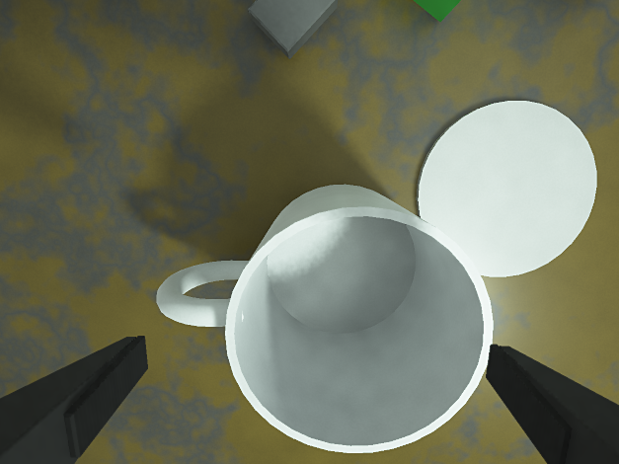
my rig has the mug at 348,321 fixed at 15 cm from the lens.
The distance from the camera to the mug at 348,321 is 15 cm.
